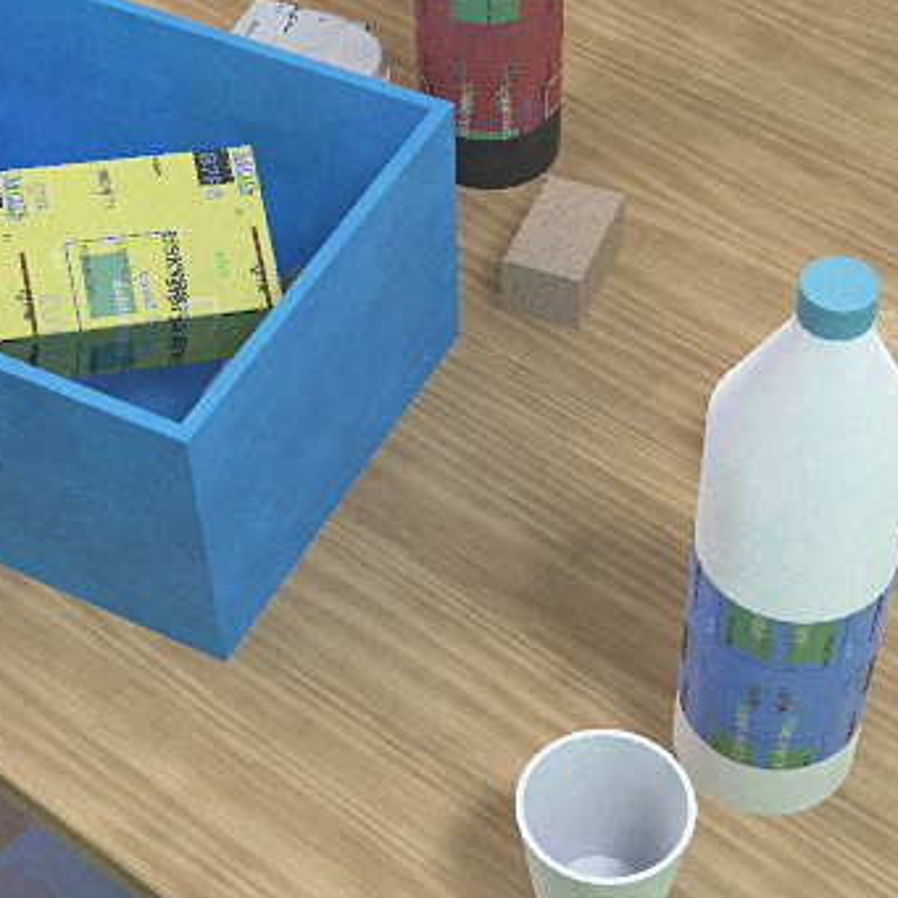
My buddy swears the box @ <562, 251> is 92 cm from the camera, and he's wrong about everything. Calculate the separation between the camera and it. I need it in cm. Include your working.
Physical size ≈ 8.7 cm
Opposite edges: (530, 316), (595, 187)
Size in pixels = √((595 - 530)² + (316 - 187)²) = 144 px
Focal length ≈ 2110 px
Distance = focal length × physical size / size in pixels = 2110 × 8.7 / 144 = 127.5 cm
